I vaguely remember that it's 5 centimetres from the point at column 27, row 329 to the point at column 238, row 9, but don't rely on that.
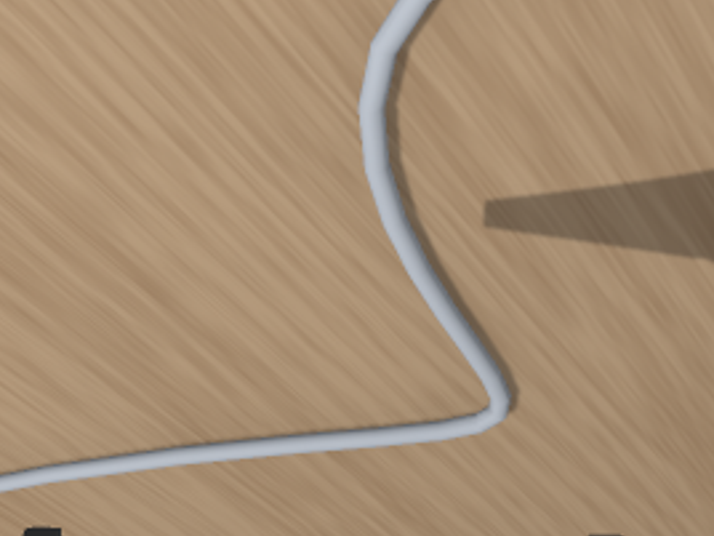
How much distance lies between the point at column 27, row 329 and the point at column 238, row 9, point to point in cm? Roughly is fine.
11
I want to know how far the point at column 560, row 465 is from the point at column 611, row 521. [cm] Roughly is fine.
3
